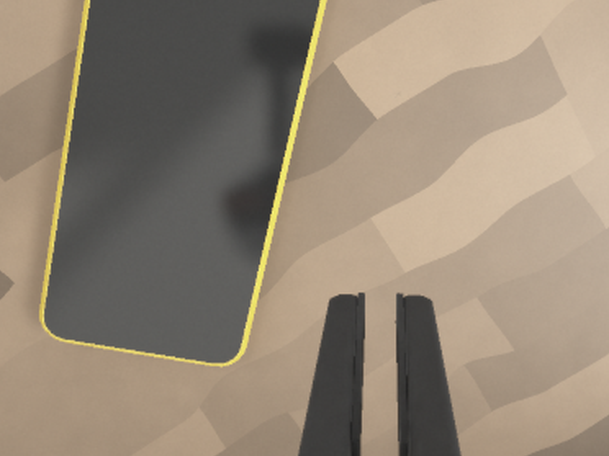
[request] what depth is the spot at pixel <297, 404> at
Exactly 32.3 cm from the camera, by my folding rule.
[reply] Based on your figure, 32.3 cm.
